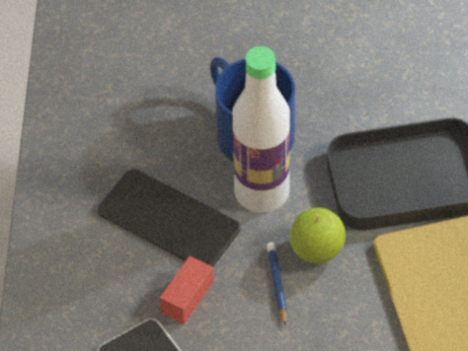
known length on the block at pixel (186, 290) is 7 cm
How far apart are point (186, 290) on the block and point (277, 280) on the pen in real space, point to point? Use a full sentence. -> The vector from point (186, 290) on the block to point (277, 280) on the pen has a length of 11 cm.
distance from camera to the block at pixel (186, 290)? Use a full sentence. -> Relative to the camera, the block at pixel (186, 290) sits at a depth of 286 cm.
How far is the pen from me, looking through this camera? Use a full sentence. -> The z-distance from the camera to the pen is 290 cm.
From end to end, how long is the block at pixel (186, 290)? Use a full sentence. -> The overall length of the block at pixel (186, 290) works out to 7 cm.
